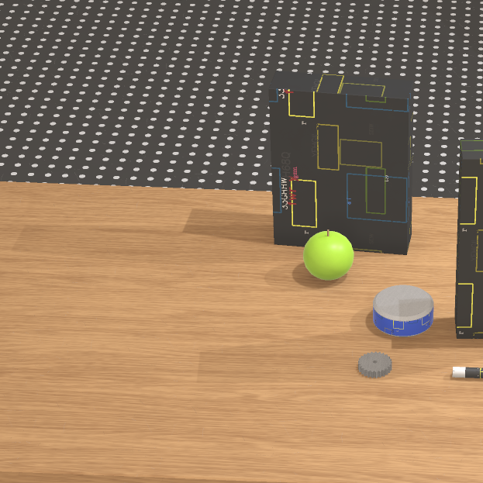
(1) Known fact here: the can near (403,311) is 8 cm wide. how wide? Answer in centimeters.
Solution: 8 cm.
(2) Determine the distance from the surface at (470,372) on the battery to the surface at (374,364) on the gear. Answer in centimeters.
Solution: Approximately 13 cm.
